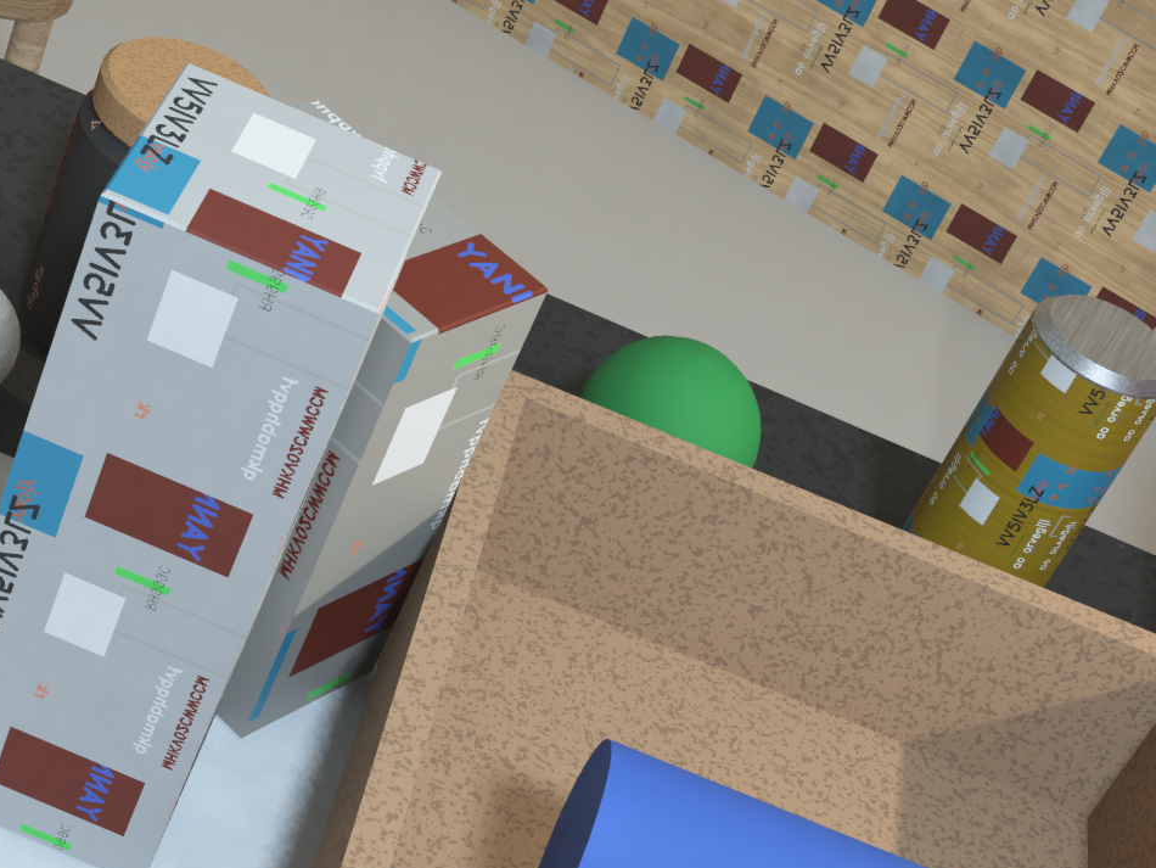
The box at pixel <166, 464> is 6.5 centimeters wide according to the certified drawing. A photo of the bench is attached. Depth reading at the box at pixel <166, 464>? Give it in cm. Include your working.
Actual size = 6.5 cm (as stated)
Opposite edges: (28, 417), (292, 527)
Size in pixels = sqrt((292 - 28)^2 + (527 - 417)^2) = 286 px
Focal length ≈ 2720 px
Distance = focal length * actual size / size in pixels = 2720 * 6.5 / 286 = 61.8 cm
